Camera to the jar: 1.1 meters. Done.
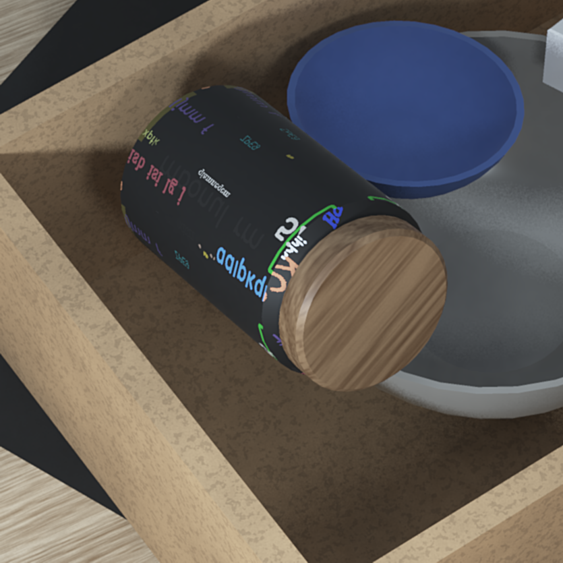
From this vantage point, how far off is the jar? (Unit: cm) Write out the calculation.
Depth = 110.0 cm (as stated)
Answer: 110.0 cm
